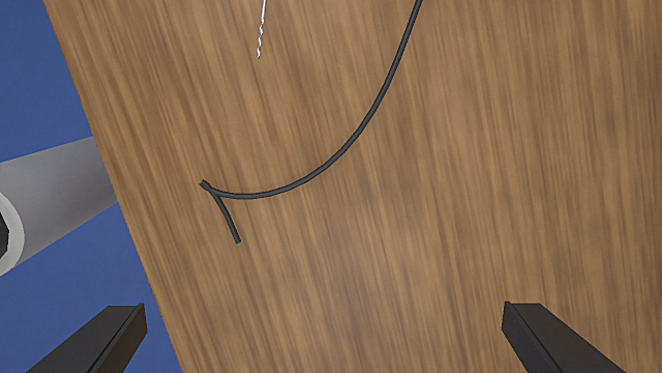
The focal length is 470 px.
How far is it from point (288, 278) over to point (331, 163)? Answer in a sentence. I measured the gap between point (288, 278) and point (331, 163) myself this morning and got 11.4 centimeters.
You said it's 11.4 centimeters.
